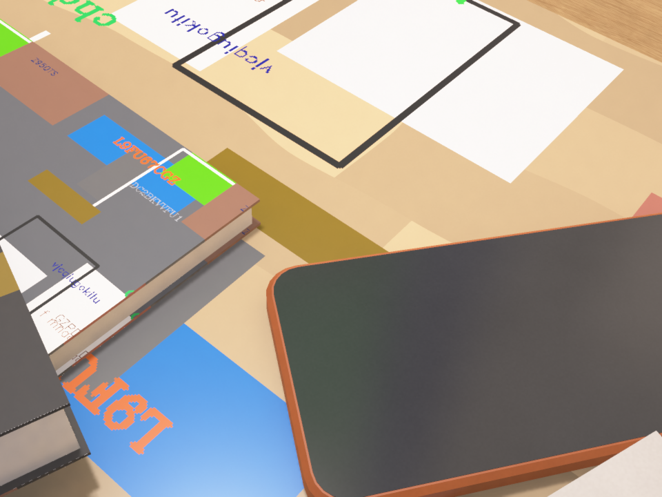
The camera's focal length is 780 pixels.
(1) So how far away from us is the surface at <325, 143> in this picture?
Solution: 26 cm
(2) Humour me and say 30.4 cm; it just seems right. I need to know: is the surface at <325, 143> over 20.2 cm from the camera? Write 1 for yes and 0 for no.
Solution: 1
